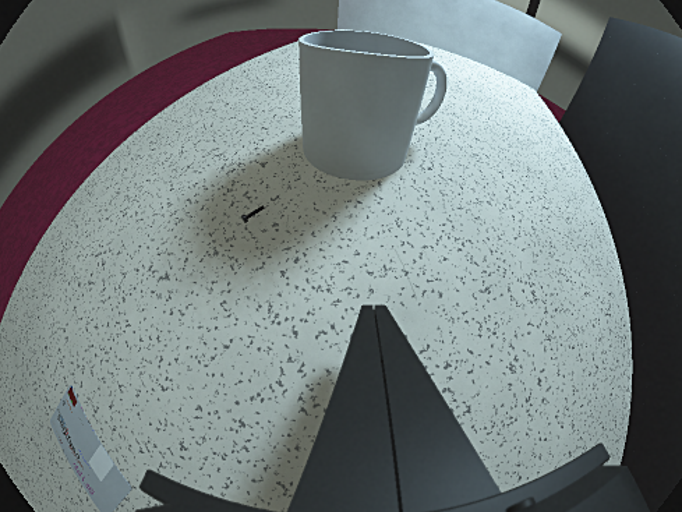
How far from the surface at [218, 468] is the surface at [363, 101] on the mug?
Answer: 21.6 cm
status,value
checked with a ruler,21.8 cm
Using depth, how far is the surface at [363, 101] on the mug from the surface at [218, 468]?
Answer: 21.8 cm
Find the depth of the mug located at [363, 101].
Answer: 12.9 cm
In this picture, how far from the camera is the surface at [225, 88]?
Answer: 28.5 cm
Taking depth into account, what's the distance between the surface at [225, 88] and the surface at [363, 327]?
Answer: 37.9 cm
